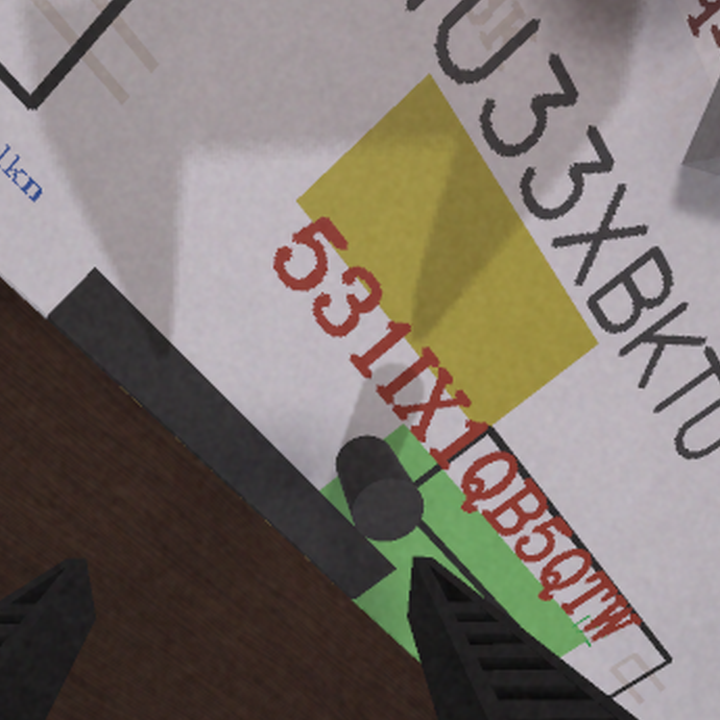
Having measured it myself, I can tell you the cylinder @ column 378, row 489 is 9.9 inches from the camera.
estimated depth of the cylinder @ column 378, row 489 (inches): 9.9
